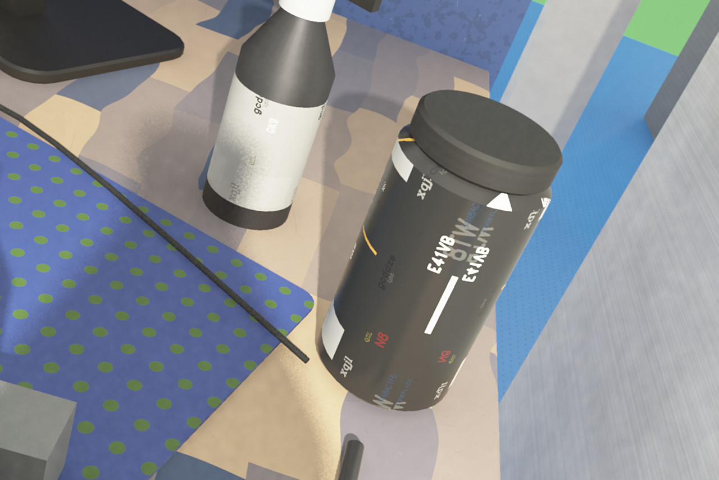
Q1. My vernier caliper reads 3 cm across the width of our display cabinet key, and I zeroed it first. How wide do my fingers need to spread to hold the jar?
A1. 7 cm

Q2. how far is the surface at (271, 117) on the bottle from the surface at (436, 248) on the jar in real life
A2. 16 cm

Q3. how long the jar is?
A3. 16 cm

